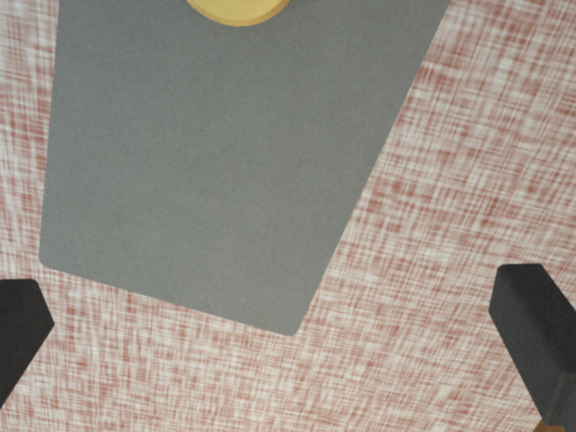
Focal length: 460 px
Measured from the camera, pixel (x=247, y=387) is 505 millimetres away.
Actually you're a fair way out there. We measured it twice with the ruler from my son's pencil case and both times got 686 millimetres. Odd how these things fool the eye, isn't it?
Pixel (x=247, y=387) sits 686 millimetres from the camera.
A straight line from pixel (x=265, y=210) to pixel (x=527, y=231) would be 306 millimetres long.
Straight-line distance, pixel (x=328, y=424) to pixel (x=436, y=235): 365 millimetres.
